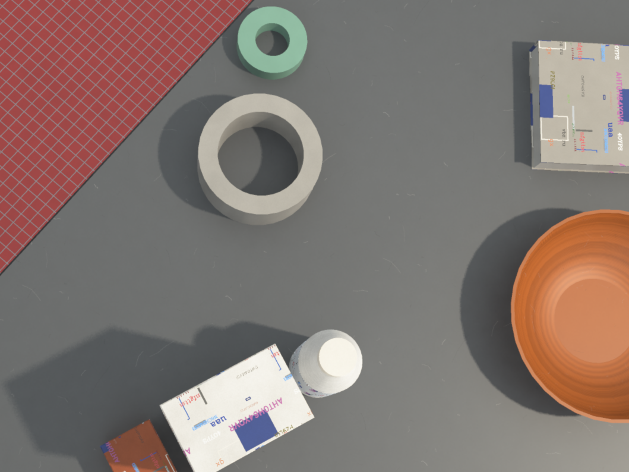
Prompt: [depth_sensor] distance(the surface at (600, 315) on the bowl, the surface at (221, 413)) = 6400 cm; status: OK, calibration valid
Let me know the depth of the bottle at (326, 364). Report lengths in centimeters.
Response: 86.6 cm

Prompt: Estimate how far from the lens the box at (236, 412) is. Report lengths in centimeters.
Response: 81.2 cm

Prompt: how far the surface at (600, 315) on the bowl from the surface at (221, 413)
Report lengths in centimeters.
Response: 6400 cm can't be right. It looks like about 40.5 cm.

